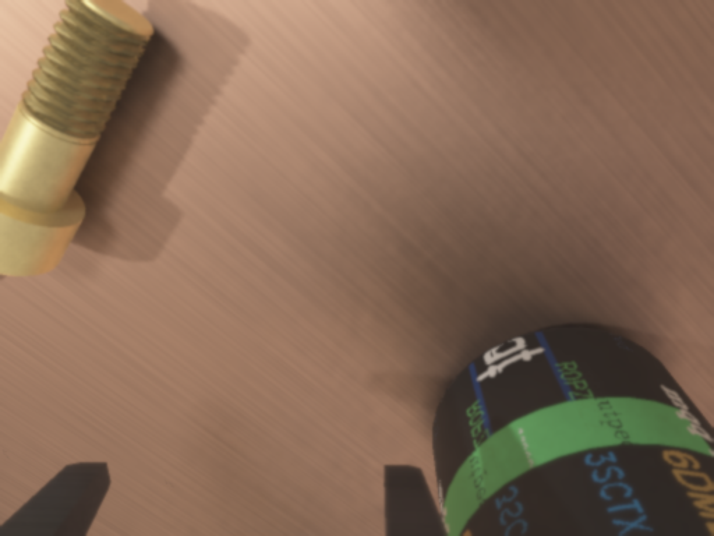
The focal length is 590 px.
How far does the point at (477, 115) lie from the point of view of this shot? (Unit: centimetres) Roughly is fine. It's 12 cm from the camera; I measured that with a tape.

12 cm.

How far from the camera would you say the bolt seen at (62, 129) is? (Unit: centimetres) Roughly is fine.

About 11 cm.

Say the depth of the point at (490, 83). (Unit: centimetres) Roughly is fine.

About 12 cm.

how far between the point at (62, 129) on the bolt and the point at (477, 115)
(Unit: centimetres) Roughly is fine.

About 8 cm.

